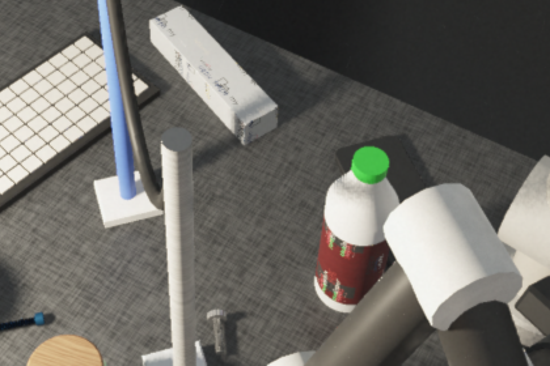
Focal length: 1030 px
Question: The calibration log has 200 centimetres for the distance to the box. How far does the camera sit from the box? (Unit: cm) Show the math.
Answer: Distance = 200.0 cm, as given
Answer: 200.0 cm
